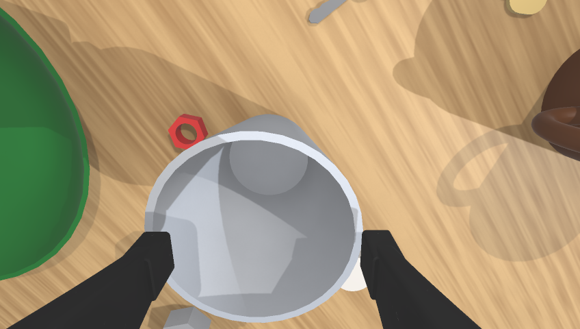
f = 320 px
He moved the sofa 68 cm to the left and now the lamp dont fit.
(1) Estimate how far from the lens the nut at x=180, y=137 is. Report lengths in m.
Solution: 0.201
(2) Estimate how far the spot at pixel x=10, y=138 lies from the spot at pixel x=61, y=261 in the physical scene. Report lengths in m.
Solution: 0.094
